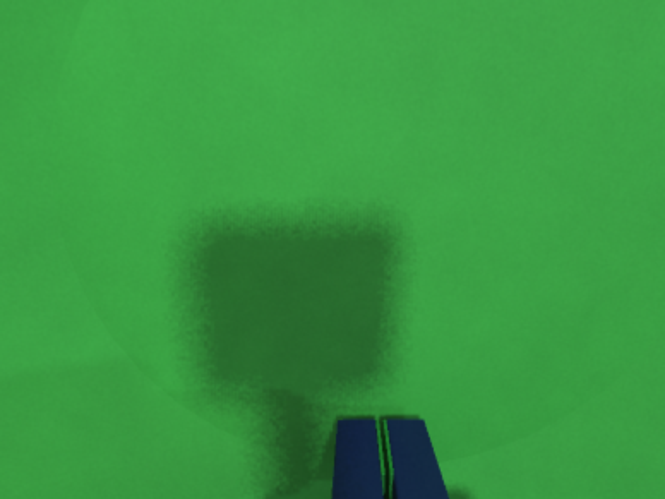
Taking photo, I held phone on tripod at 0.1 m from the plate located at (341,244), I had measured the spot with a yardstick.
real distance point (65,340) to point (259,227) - 0.05 m
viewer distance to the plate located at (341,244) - 0.1 m
